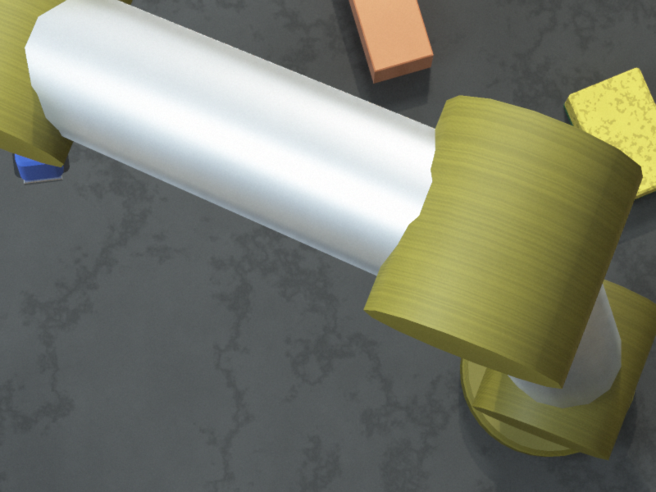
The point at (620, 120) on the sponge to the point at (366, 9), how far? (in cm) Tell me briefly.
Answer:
About 20.2 centimetres, straight-line.
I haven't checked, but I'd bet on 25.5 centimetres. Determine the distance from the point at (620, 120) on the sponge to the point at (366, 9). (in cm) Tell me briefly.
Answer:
That's roughly 20.2 centimetres.
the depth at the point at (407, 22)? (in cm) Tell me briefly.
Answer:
135.2 centimetres, roughly.
